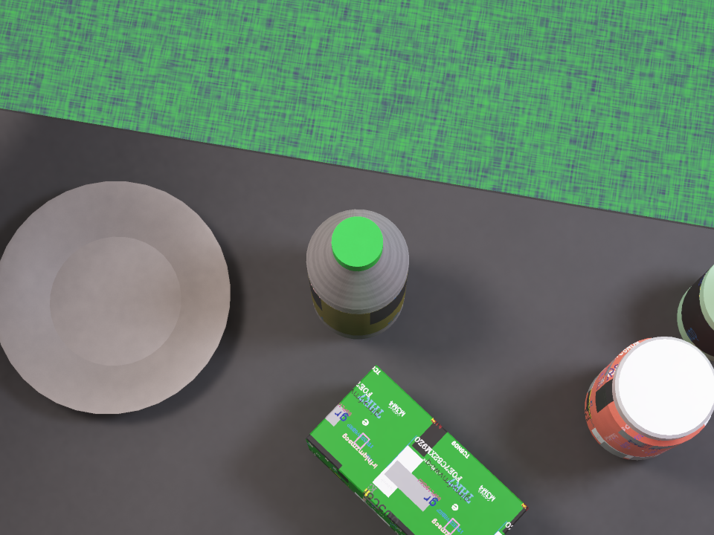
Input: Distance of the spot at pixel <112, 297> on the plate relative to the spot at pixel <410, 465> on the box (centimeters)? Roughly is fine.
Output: 24
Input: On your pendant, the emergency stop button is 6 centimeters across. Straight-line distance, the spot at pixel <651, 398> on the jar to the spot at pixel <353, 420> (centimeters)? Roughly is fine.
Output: 18
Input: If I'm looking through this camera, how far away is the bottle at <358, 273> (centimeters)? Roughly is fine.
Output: 91
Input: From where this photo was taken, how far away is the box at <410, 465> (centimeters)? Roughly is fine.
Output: 94
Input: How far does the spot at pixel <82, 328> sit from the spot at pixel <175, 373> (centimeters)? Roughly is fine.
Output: 7
